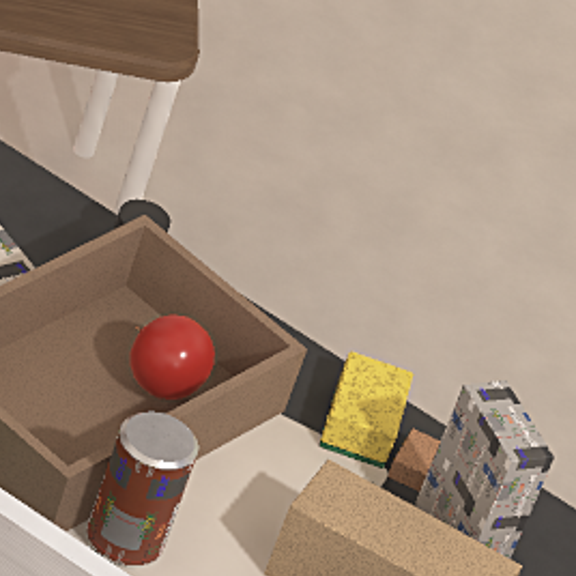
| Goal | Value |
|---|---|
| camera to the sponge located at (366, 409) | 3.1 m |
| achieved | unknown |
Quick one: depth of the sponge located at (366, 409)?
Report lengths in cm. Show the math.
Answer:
Real size ≈ 5.9 cm
Edge pixels: (334, 399), (400, 421)
Size in pixels = √((400 − 334)² + (421 − 399)²) = 70 px
Focal length ≈ 4170 px
Depth = focal length × real size / size in pixels = 4170 × 5.9 / 70 = 351.5 cm
